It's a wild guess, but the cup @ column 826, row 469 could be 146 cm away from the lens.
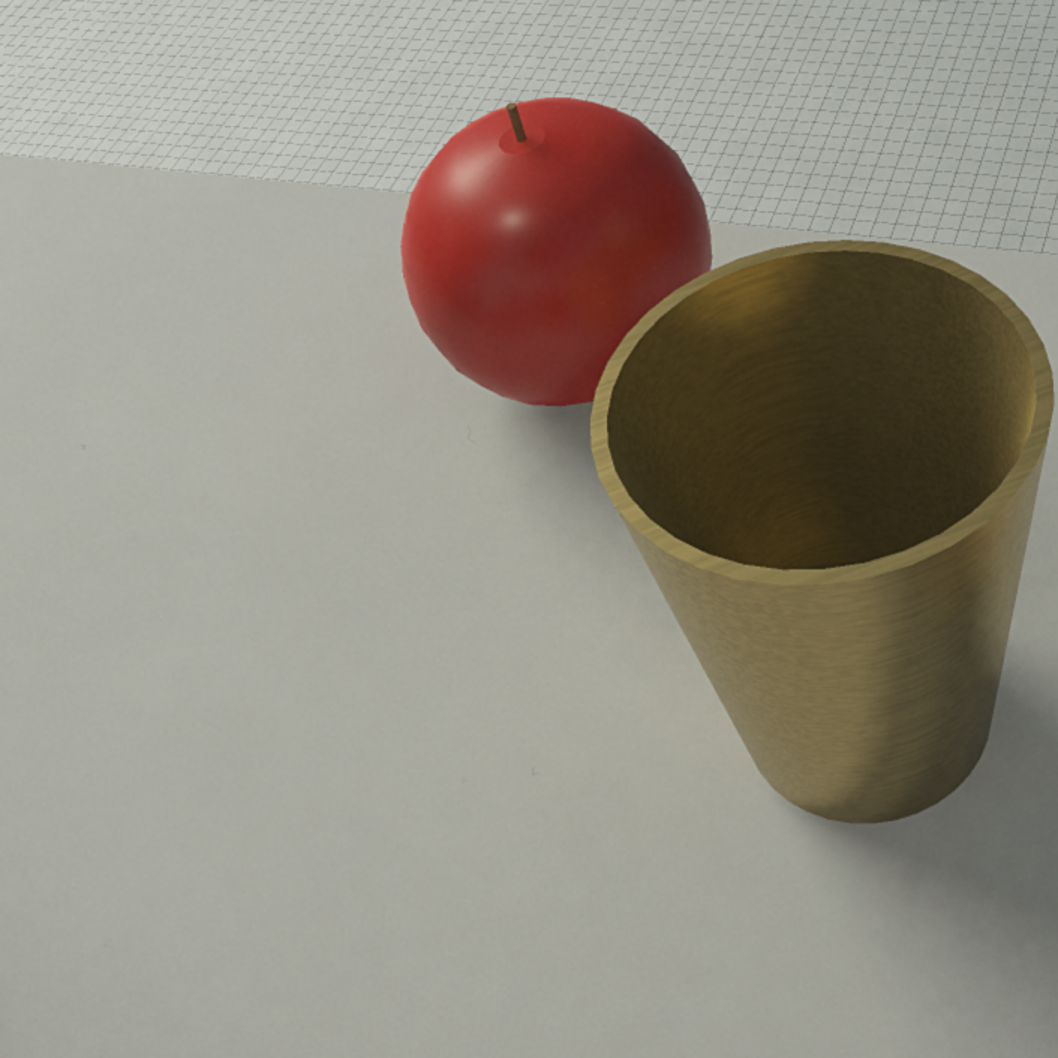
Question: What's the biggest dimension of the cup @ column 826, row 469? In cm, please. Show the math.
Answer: Distance ≈ 29.9 cm
Edge pixels: (753, 758), (856, 241)
Size in pixels = √((856 - 753)² + (758 - 241)²) = 527 px
Focal length ≈ 1490 px
Real size = distance × size in pixels / focal length = 29.9 × 527 / 1490 = 10.6 cm
